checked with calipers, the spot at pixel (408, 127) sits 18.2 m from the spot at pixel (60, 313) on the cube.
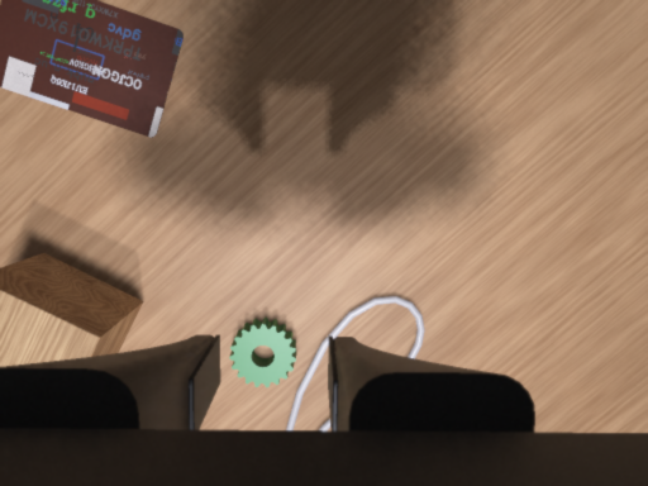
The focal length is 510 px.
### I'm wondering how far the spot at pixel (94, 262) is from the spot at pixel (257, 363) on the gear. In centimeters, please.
about 10 cm

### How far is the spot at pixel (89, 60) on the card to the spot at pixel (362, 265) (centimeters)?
about 16.9 cm

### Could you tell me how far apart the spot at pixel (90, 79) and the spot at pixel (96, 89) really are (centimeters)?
about 0.5 cm

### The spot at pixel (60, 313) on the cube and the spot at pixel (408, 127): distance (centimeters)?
It looks closer to 18.2 cm, so I'd double-check that 18.2 m.

